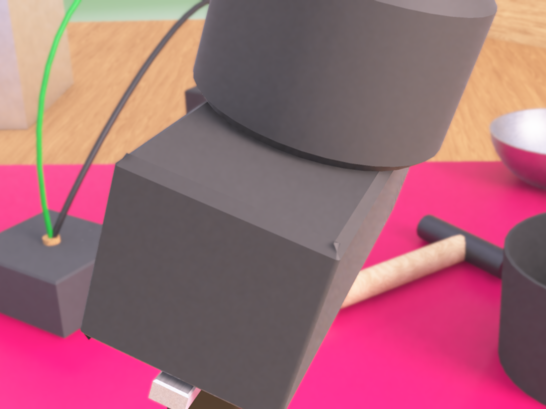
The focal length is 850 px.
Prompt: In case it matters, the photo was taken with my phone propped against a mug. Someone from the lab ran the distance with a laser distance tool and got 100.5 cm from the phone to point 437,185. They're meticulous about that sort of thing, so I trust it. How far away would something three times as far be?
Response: It works out to 301.5 cm.

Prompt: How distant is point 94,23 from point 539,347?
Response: Going straight from point 539,347 to point 94,23 covers 507.2 cm.

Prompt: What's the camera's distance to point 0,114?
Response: The distance from the camera to point 0,114 is 344.6 cm.

